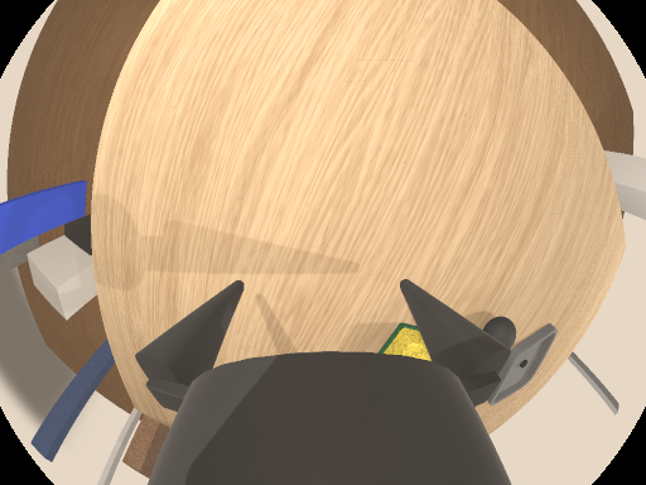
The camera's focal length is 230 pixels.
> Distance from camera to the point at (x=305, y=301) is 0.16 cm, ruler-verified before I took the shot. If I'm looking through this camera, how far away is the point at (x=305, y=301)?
Roughly 0.164 m. The 0.16 cm figure must have the wrong number or unit.
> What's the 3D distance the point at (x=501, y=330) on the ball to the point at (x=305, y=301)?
0.188 m.
